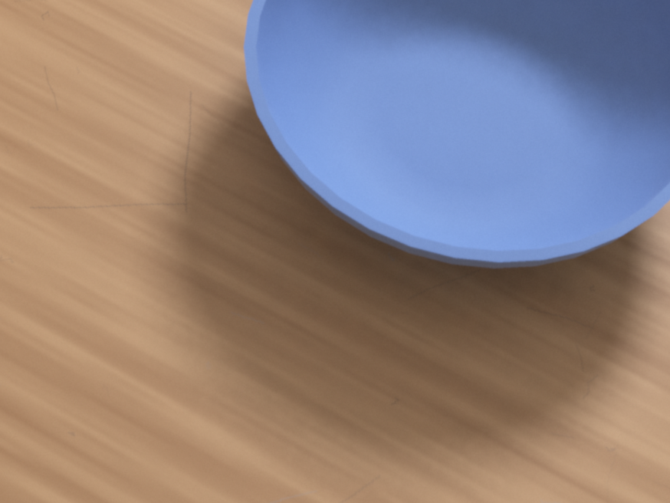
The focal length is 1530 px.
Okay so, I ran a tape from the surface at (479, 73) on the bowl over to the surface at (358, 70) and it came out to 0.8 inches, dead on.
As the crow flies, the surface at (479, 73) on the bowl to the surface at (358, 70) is 0.8 inches.
